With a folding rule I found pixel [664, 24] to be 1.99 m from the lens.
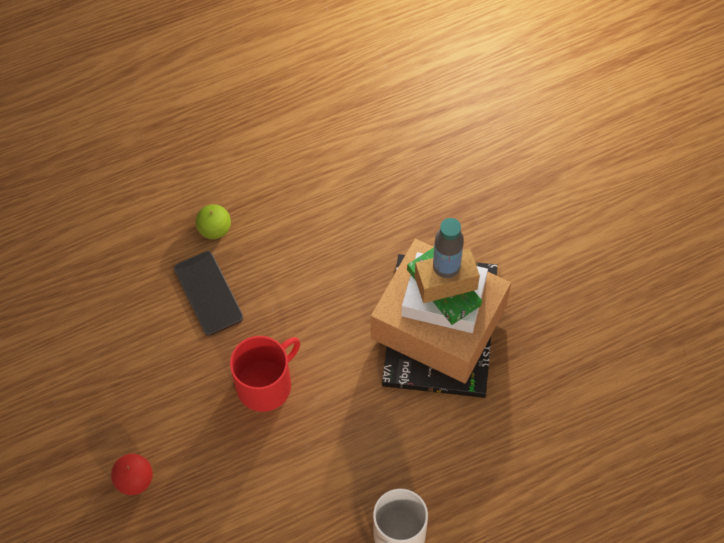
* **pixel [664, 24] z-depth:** 1.99 m
